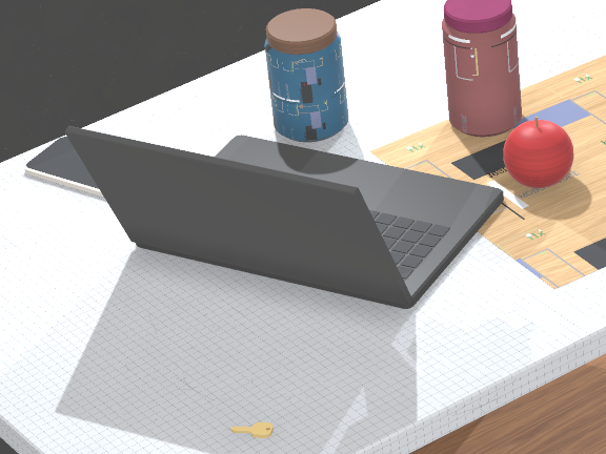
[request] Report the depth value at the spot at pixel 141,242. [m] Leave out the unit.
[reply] 2.93
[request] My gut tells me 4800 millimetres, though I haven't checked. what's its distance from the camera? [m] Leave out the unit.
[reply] 2.93
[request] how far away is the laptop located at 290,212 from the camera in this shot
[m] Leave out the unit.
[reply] 2.74
